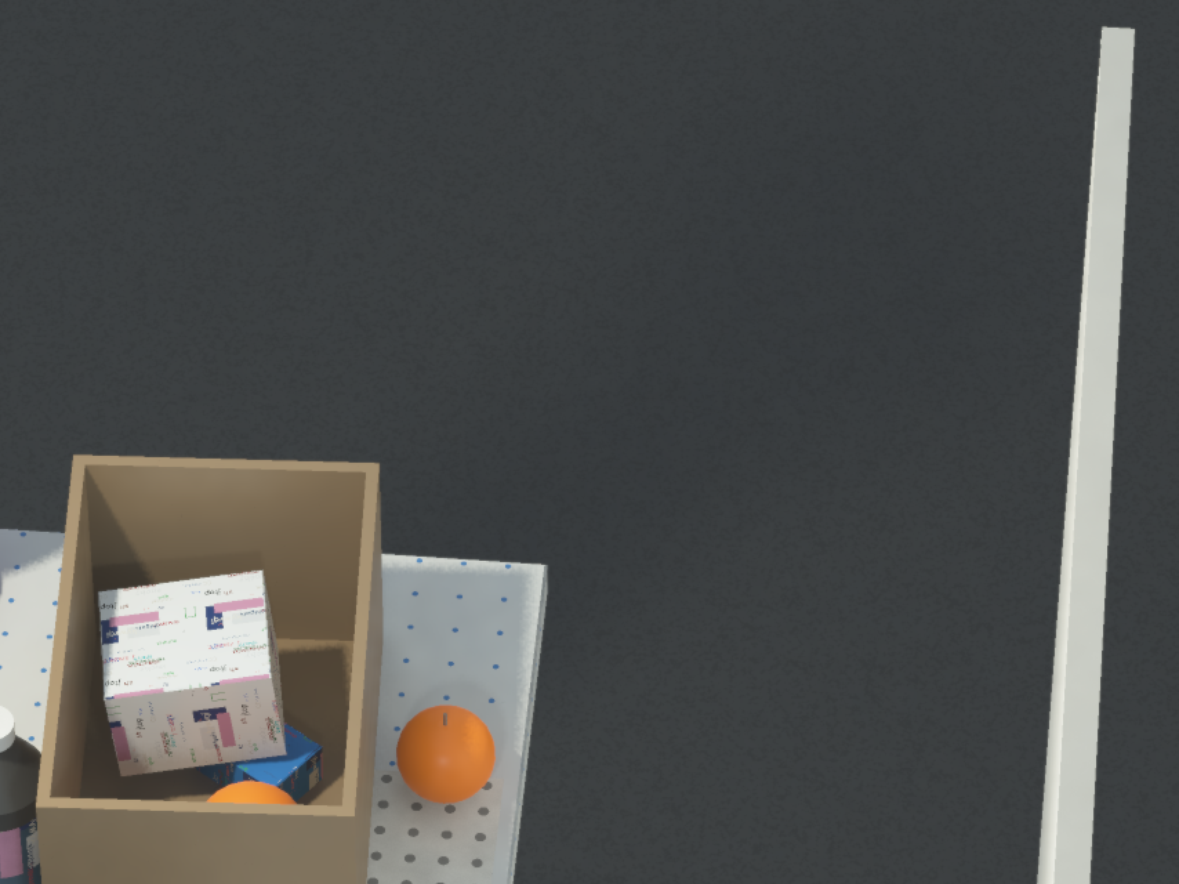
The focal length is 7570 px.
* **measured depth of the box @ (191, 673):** 489cm
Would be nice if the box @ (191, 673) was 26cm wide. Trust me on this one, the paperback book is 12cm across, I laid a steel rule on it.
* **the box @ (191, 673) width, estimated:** 11cm
